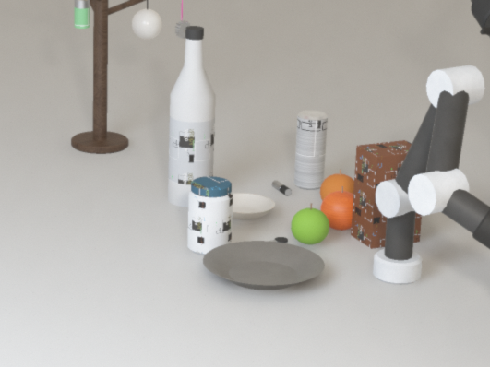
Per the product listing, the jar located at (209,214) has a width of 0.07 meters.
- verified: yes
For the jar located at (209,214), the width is 0.07 meters.
